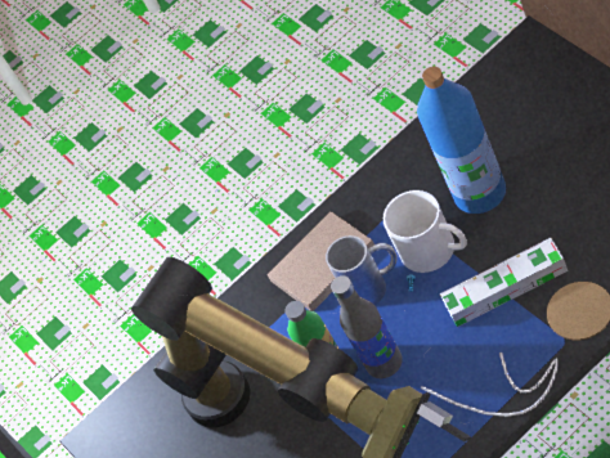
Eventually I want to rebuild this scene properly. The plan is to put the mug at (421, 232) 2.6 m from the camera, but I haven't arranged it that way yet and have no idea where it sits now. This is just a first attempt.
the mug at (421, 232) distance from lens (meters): 2.87
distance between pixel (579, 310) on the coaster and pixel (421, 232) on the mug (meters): 0.31
